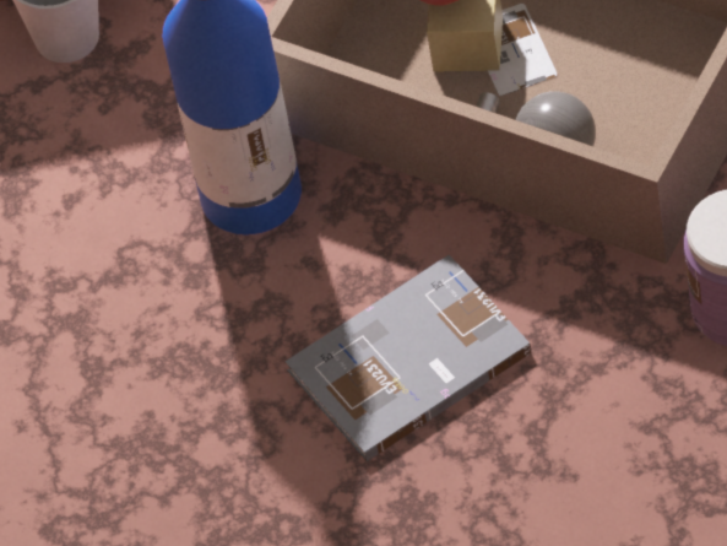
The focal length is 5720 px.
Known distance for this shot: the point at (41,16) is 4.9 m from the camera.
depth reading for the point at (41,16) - 4.9 m
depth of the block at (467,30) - 4.9 m
